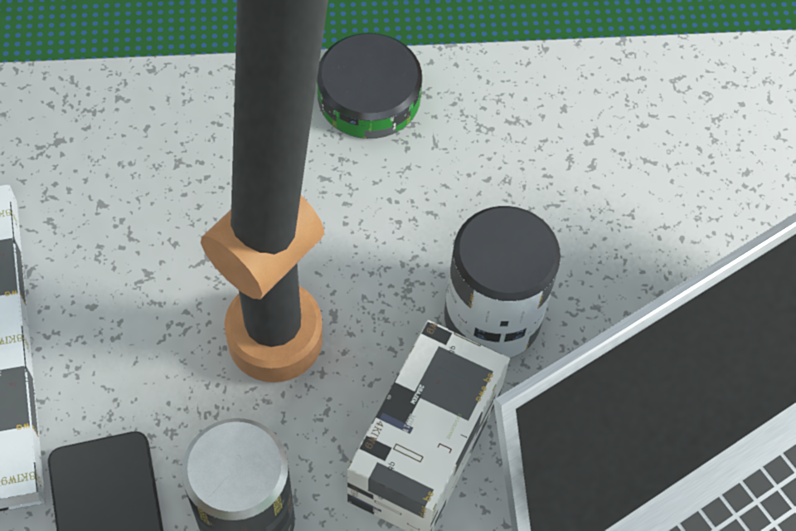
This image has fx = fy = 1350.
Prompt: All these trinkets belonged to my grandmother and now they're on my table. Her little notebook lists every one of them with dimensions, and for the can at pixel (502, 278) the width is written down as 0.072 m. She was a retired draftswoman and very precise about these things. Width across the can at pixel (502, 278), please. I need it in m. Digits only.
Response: 0.072

